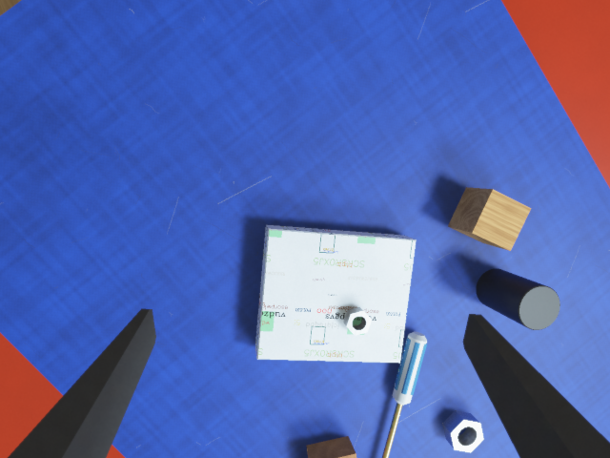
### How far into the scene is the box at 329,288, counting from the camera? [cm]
approximately 29.2 cm

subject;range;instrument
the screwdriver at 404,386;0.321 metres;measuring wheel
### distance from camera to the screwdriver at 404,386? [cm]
32.1 cm

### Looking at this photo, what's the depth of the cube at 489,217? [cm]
approximately 29.3 cm

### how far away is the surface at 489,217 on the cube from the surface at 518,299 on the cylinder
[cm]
approximately 5.9 cm

